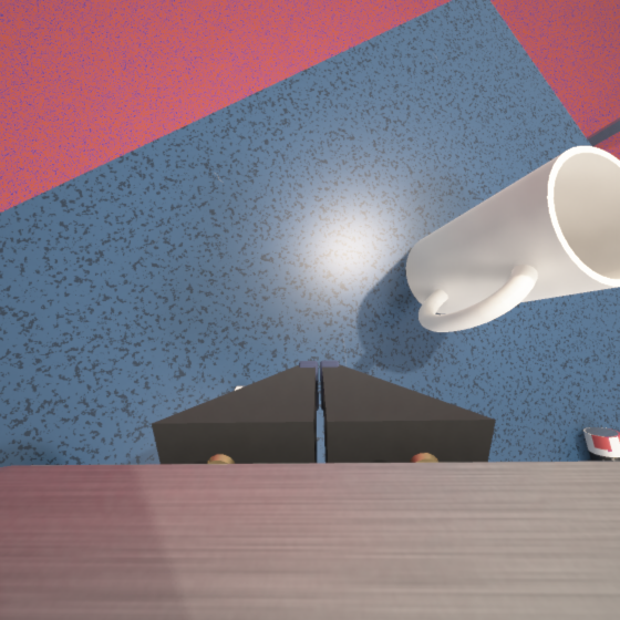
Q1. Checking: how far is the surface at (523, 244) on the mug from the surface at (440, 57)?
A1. approx. 24.1 cm

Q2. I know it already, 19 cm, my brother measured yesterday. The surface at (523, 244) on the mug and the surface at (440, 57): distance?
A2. 19 cm

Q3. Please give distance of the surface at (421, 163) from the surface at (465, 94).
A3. approx. 7.5 cm

